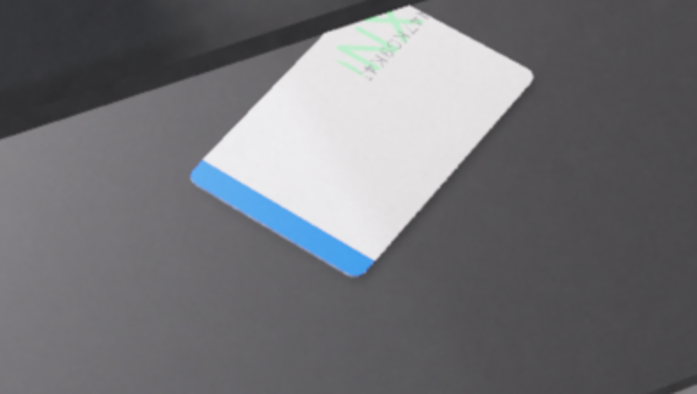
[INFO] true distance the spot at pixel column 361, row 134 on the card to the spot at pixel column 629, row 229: 3 inches.
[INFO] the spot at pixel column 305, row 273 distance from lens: 23 inches.
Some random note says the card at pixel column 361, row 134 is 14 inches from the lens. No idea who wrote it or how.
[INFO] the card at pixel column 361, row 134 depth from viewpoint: 24 inches.
